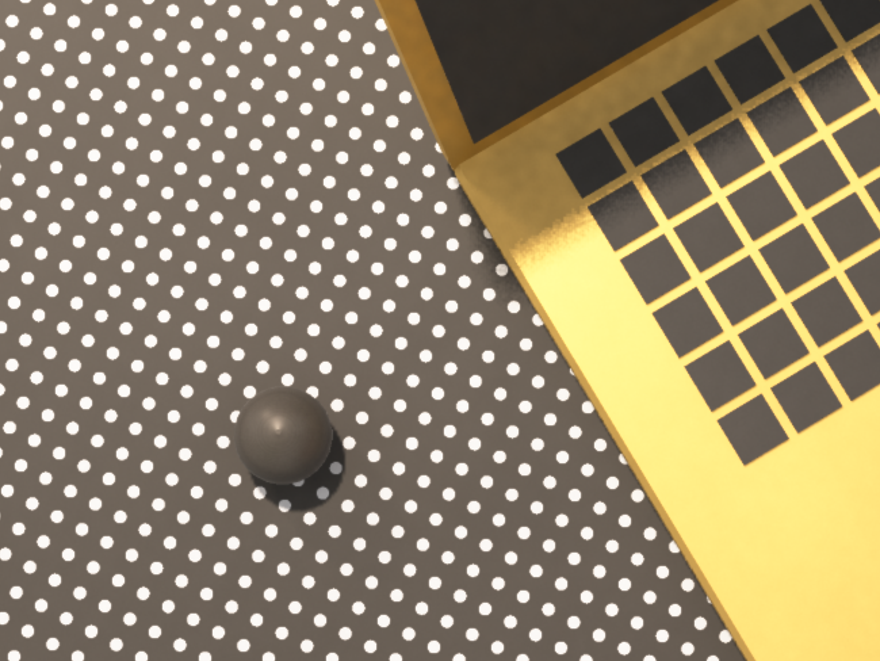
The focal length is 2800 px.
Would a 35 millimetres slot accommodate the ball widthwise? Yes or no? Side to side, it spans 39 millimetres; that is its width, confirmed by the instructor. no
